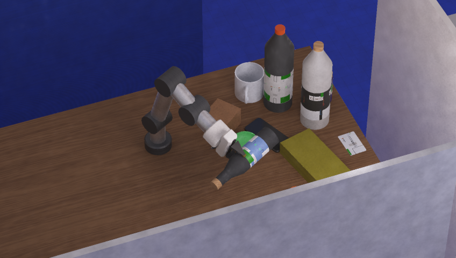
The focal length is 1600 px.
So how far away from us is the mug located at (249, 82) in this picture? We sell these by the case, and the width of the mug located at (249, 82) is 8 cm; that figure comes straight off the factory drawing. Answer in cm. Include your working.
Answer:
True size = 8.0 cm (from the question)
Opposite edges: (235, 83), (263, 83)
Size in the image = 263 − 235 = 28 px
Depth = focal length × true size / size in the image = 1600 × 8.0 / 28 = 457.1 cm
